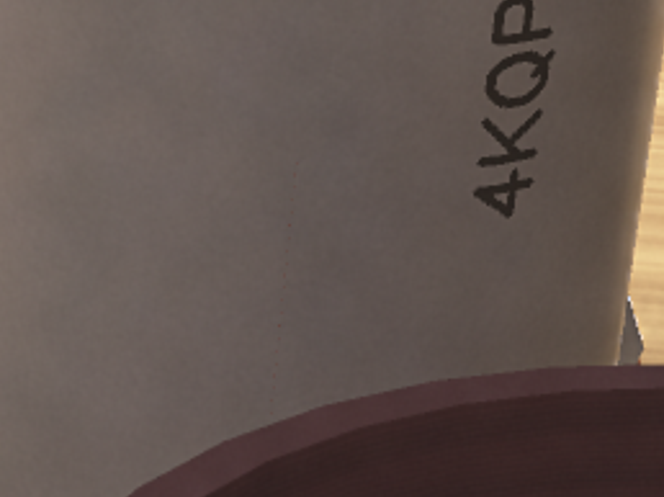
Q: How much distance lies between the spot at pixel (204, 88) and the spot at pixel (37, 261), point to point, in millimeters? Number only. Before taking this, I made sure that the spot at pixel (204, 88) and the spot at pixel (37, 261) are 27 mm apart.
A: 27
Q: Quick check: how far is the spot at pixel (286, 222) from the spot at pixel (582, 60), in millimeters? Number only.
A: 33
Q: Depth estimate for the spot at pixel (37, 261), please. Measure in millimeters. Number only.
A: 338
